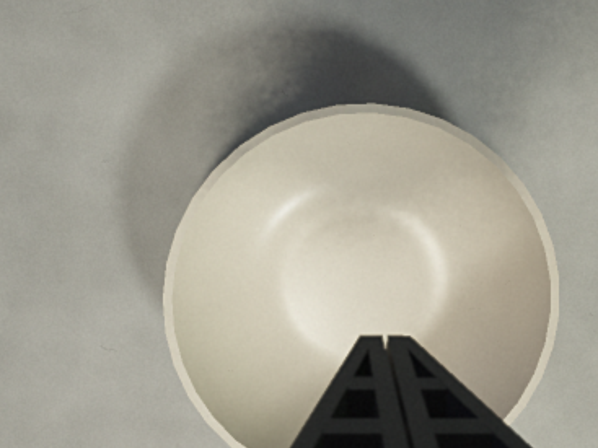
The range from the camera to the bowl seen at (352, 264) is 21 centimetres.
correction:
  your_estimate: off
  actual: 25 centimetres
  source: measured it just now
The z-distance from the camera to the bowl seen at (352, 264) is 25 centimetres.
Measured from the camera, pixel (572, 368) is 26 centimetres away.
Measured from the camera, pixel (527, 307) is 23 centimetres away.
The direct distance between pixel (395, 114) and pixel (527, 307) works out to 10 centimetres.
